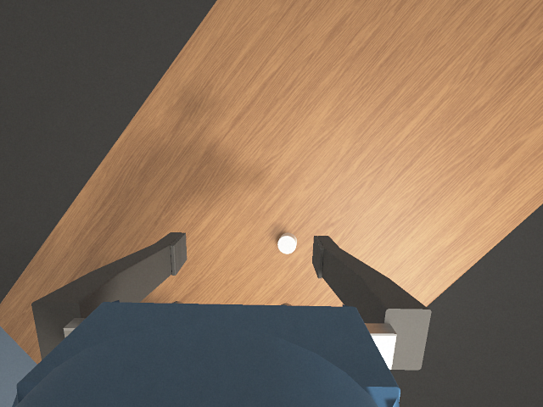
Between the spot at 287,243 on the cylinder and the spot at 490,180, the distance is 0.336 meters.
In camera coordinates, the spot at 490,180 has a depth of 0.416 meters.
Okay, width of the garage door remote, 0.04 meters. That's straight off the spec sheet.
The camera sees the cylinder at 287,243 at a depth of 0.449 meters.
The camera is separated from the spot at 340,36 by 0.433 meters.
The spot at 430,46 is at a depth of 0.413 meters.
